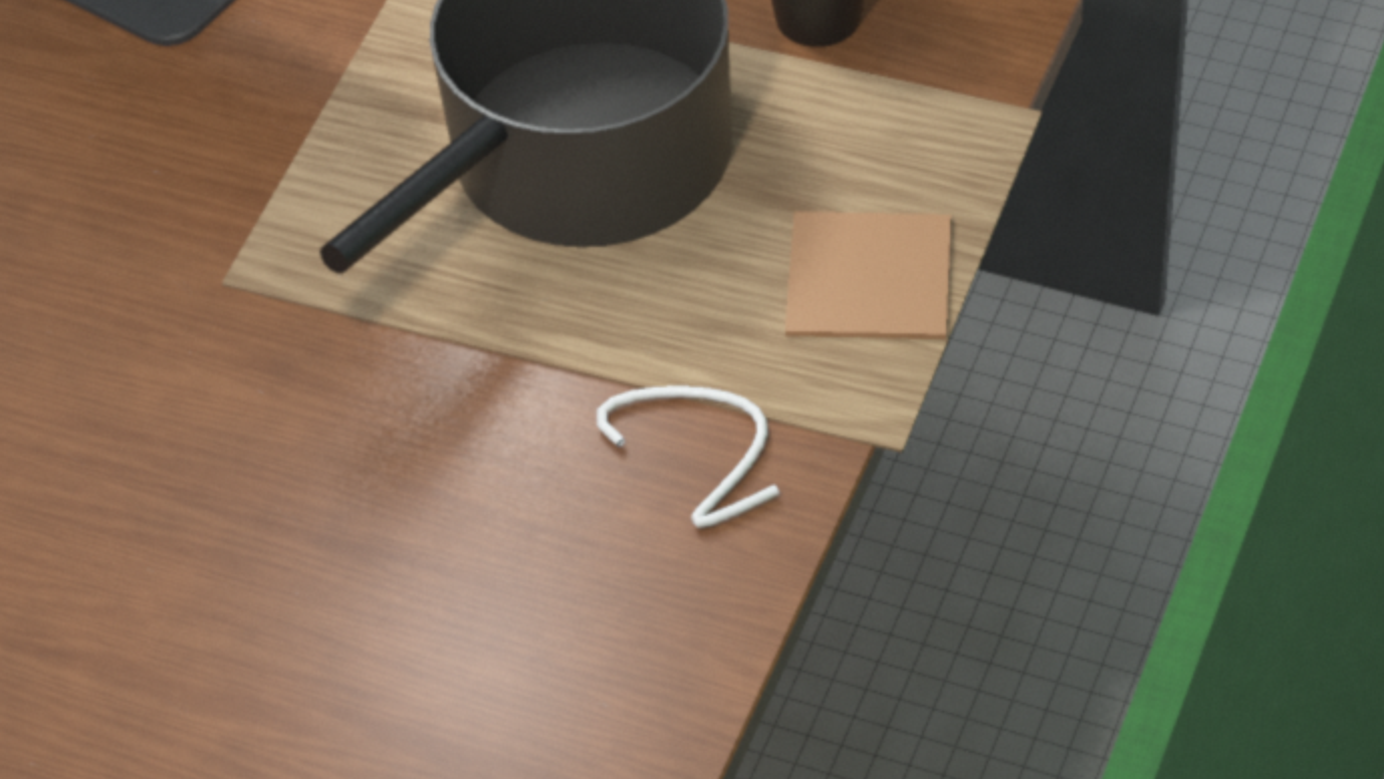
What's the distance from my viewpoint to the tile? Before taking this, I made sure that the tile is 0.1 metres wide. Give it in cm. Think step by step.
Actual size = 10.0 cm (as stated)
Opposite edges: (791, 273), (947, 277)
Size in the image = √((947 − 791)² + (277 − 273)²) = 156 px
Focal length ≈ 3450 px
Distance from the camera = focal length × actual size / size in the image = 3450 × 10.0 / 156 = 221.2 cm
